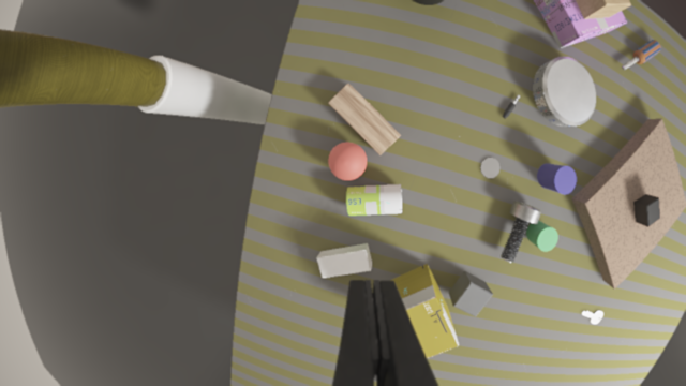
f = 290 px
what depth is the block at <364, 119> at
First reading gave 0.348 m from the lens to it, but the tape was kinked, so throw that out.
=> Somewhere near 0.314 m.
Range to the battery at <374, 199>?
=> Estimated at 0.319 m.
